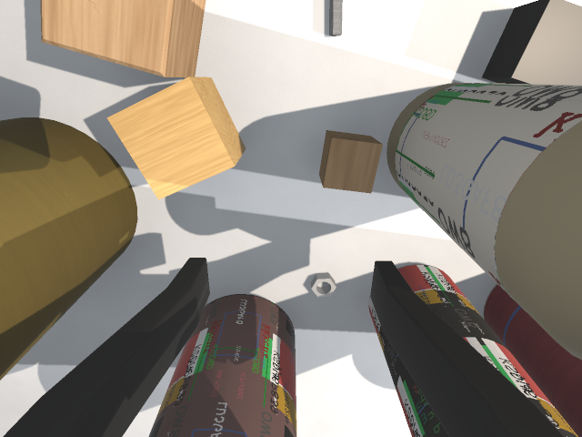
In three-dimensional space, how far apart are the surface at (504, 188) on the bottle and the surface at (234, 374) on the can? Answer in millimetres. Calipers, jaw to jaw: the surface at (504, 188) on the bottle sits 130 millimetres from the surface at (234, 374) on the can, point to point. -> 130 millimetres
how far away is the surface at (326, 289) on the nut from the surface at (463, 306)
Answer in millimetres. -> About 76 millimetres
